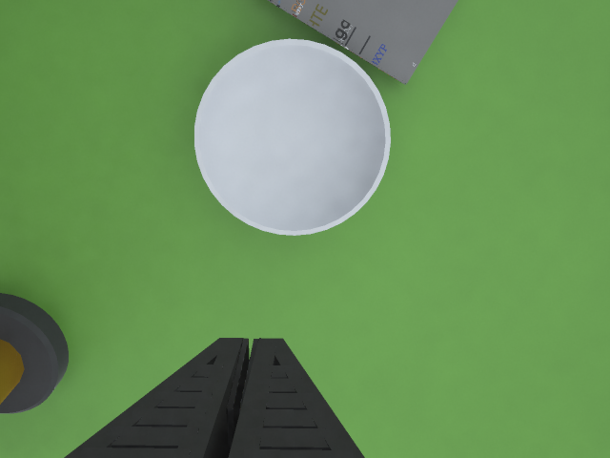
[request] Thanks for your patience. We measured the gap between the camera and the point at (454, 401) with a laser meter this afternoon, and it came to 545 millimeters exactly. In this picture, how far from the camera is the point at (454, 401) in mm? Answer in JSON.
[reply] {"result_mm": 545}
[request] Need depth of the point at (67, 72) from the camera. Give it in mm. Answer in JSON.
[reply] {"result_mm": 441}
